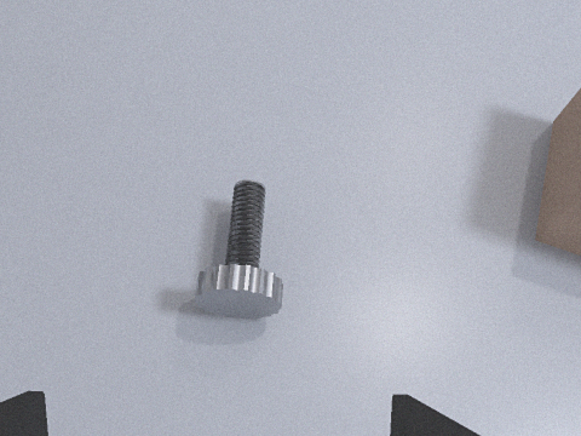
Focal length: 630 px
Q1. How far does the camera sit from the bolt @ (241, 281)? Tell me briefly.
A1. The bolt @ (241, 281) is at a depth of 19.6 cm.

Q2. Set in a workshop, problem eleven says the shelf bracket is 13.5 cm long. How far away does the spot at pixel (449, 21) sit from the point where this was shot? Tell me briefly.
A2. The range from the camera to the spot at pixel (449, 21) is 29.8 cm.

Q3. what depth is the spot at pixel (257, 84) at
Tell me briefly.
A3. The camera sees the spot at pixel (257, 84) at a depth of 26.8 cm.

